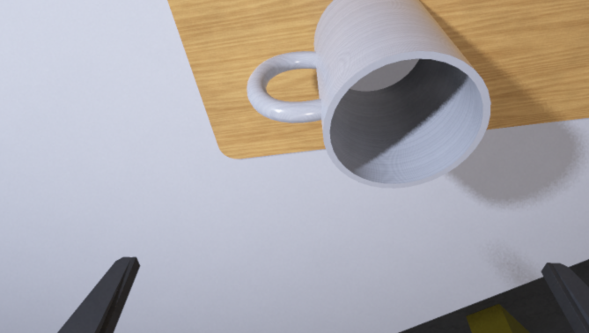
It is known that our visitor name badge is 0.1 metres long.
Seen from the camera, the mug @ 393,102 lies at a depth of 0.24 metres.
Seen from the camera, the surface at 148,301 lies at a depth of 0.43 metres.
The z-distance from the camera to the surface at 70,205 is 0.33 metres.
